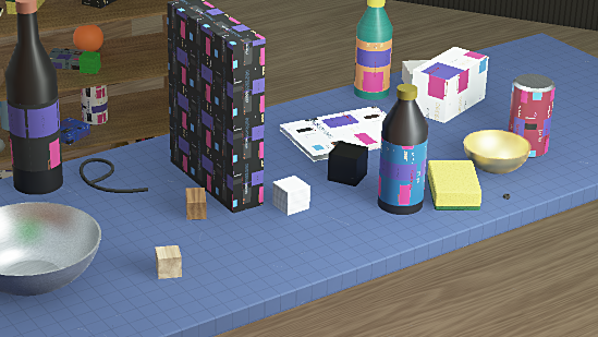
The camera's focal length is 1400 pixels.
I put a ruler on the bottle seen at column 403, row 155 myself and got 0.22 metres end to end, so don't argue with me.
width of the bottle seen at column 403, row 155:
0.07 metres
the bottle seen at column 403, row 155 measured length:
0.22 metres
